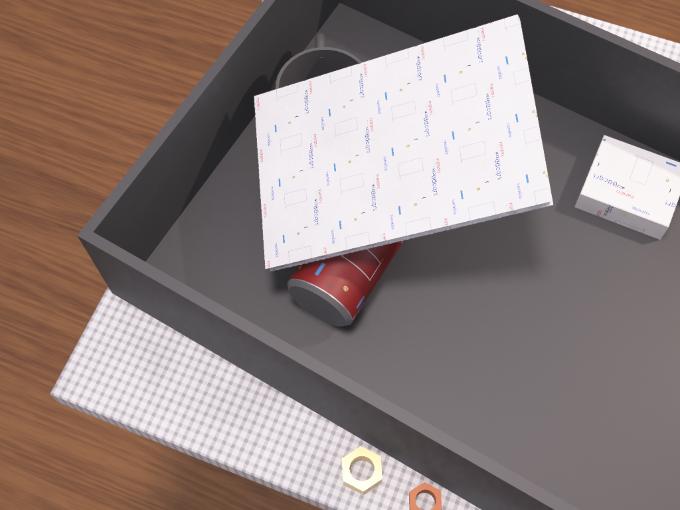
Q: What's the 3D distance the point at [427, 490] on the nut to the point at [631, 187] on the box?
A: Close to 336 millimeters.
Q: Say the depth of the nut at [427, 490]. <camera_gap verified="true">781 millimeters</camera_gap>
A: 781 millimeters from the camera.
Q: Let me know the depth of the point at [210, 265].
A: Depth: 880 millimeters.
